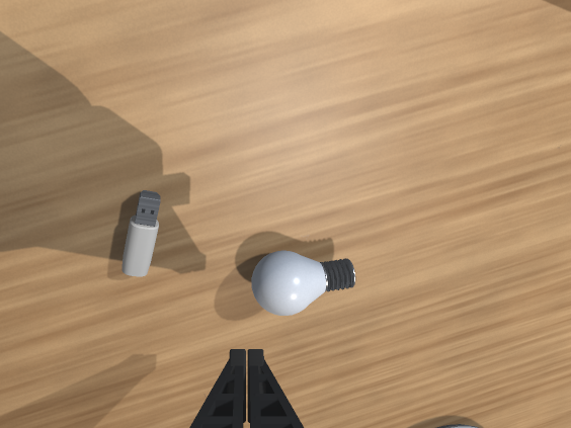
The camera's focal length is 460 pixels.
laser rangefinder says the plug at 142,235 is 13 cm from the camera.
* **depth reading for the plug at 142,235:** 13 cm
